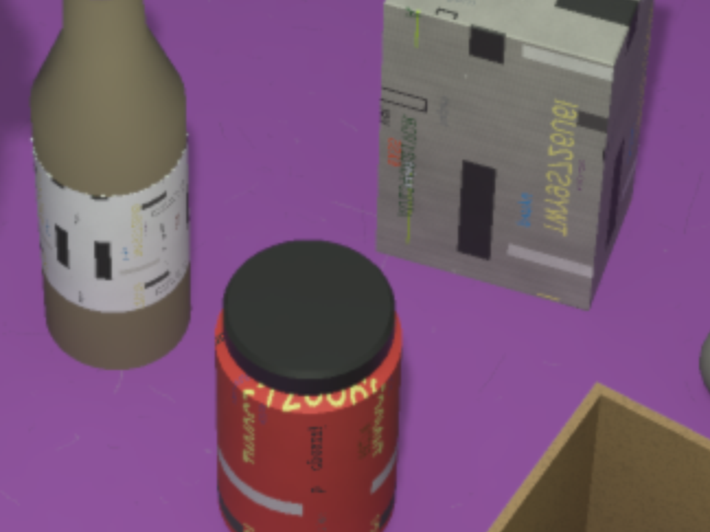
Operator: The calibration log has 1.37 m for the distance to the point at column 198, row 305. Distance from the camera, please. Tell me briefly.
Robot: 1.37 m.
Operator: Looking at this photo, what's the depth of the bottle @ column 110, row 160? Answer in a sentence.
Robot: It's 1.27 m away.
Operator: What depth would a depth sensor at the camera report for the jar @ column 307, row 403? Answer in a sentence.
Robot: That's 1.24 m.
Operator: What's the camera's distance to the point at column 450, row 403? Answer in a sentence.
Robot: It's 1.35 m away.
